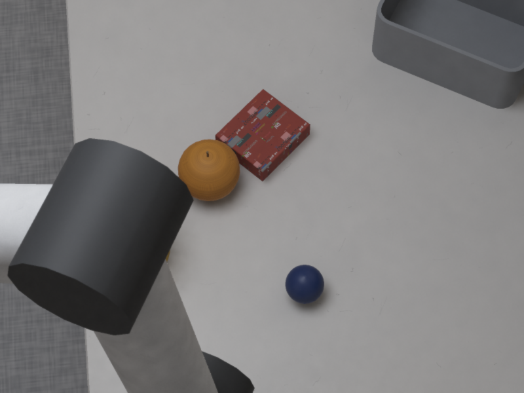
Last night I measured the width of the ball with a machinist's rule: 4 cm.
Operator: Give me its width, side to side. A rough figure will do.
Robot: 4 cm
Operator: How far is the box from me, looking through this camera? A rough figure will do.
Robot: 146 cm
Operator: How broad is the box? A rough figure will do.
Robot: 8 cm
